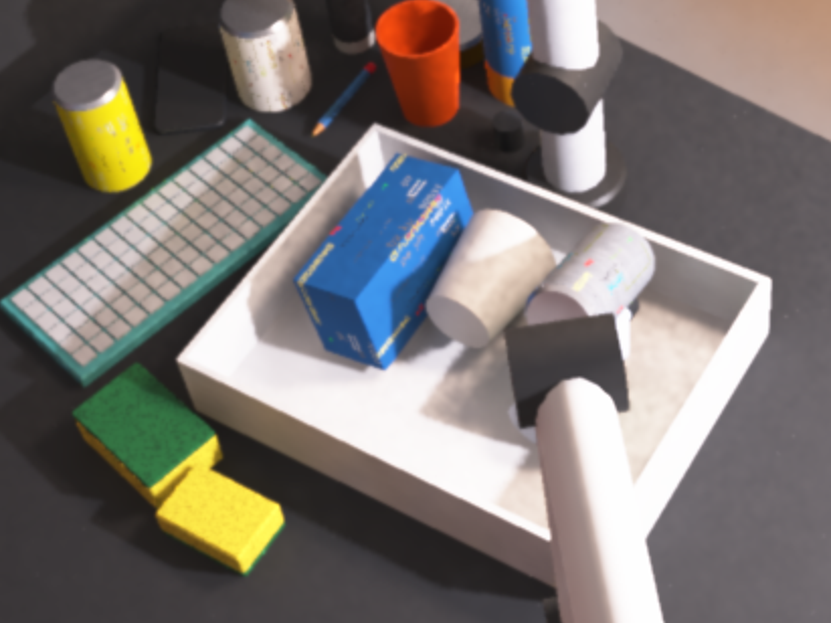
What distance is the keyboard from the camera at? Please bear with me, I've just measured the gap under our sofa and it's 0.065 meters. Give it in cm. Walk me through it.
Real size ~ 29.7 cm
Endpoints: (41, 345), (295, 154)
Apparent size = sqrt((295 - 41)**2 + (345 - 154)**2) = 318 px
Focal length ~ 1740 px
Depth = focal length * real size / apparent size = 1740 * 29.7 / 318 = 162.5 cm
